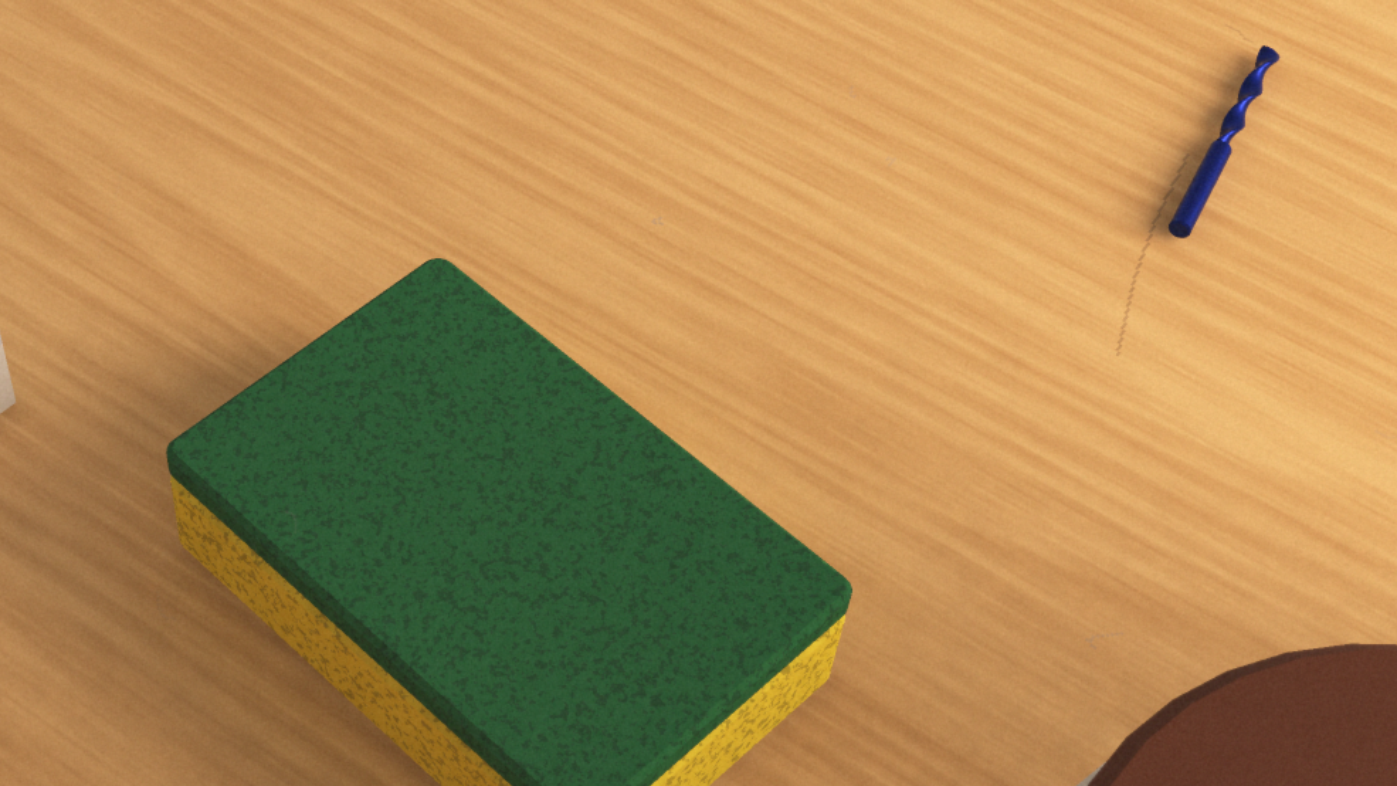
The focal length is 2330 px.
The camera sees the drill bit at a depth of 42 centimetres.
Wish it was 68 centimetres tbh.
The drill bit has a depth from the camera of 42 centimetres.
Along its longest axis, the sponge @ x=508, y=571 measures 9 centimetres.
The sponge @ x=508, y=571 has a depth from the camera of 34 centimetres.
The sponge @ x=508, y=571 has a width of 6 centimetres.
